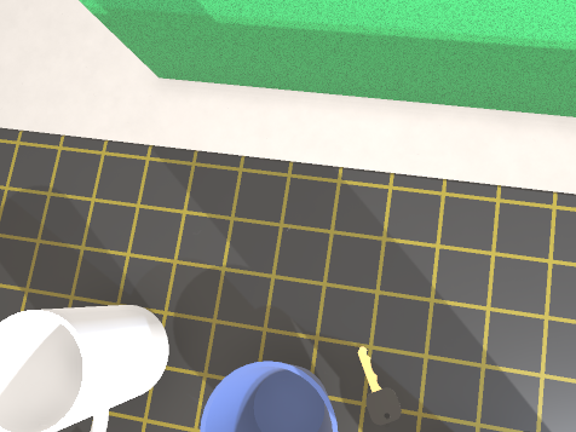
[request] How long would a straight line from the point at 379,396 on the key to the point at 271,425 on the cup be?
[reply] 8 centimeters
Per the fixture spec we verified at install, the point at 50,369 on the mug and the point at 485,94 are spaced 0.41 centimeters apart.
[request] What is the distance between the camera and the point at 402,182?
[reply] 39.4 centimeters
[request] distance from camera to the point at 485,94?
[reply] 103.7 centimeters
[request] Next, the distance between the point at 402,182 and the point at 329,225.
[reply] 6.4 centimeters
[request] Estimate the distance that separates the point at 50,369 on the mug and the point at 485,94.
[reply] About 93.9 centimeters, going by the photo. Is 0.41 centimeters a typo?
